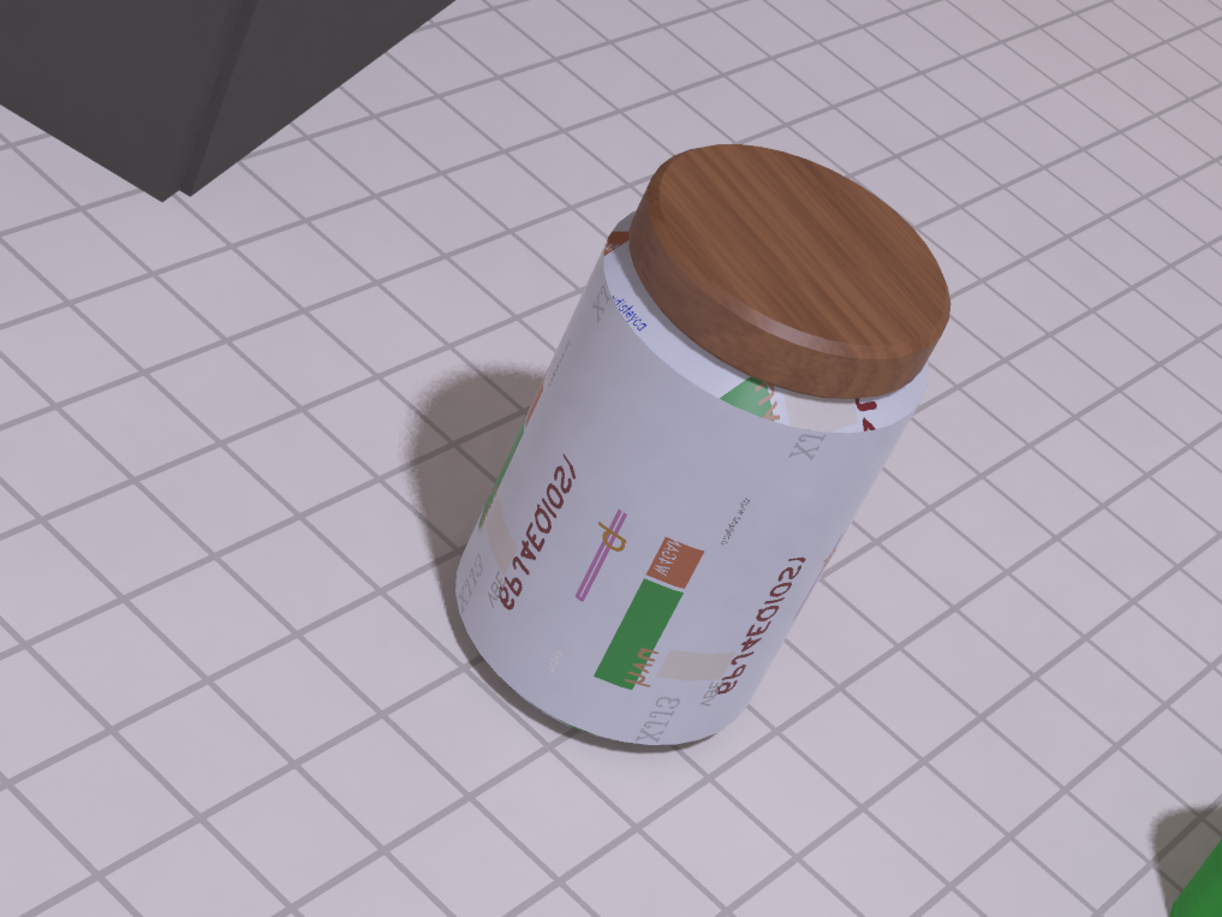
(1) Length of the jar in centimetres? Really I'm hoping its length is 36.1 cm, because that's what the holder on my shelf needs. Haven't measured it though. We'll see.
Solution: Approximately 13.8 cm
